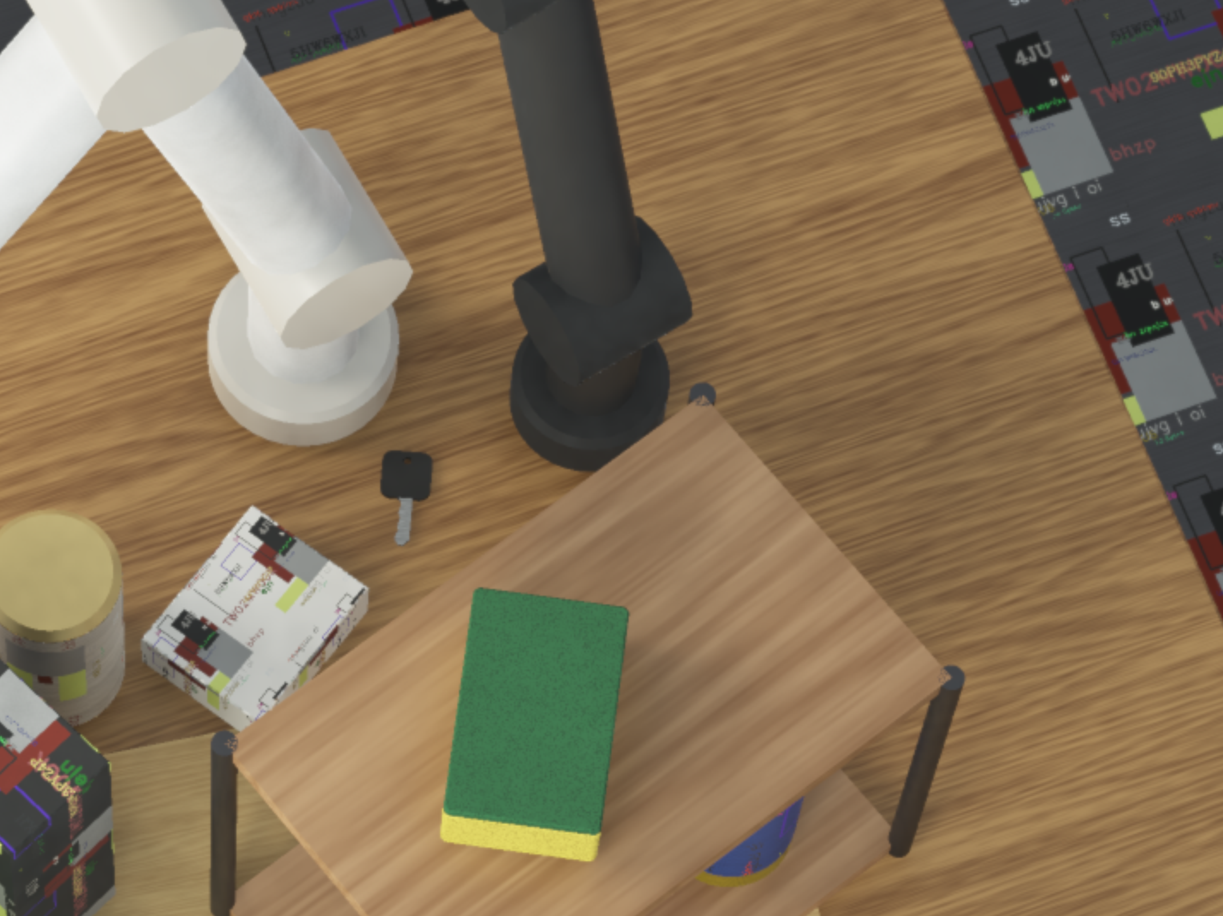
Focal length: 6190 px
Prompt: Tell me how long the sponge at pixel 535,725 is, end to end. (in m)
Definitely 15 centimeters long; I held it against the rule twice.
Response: The span of the sponge at pixel 535,725 along its longest direction is 0.15 metres.

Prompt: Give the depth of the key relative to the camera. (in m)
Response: Relative to the camera, the key sits at a depth of 4.04 metres.

